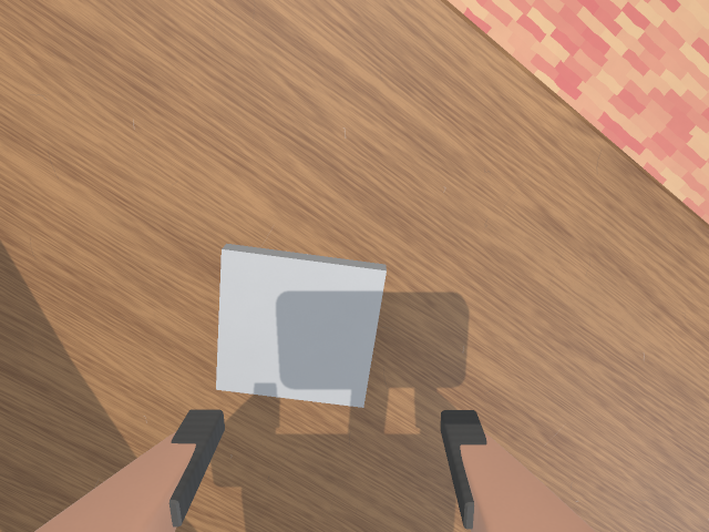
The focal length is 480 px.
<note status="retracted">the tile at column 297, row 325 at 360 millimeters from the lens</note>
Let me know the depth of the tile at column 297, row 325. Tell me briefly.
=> Estimated at 220 millimeters.
